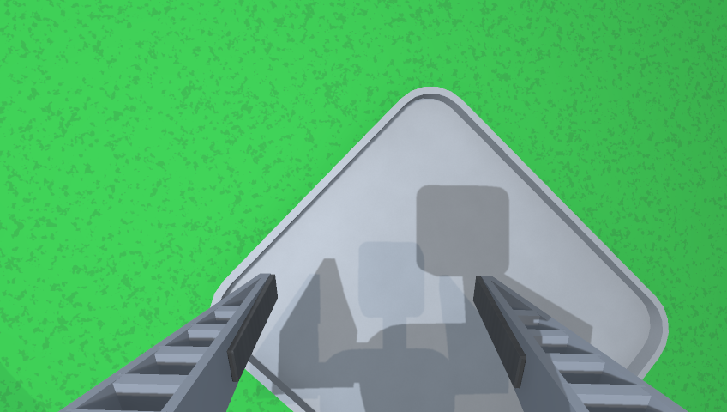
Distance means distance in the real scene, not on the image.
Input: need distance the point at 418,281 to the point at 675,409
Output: approx. 164 mm
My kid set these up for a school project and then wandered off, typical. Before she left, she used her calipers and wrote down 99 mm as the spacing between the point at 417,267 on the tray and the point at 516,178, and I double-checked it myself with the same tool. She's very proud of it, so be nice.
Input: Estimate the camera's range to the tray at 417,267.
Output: approx. 228 mm
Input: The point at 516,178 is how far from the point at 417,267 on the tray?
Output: 99 mm
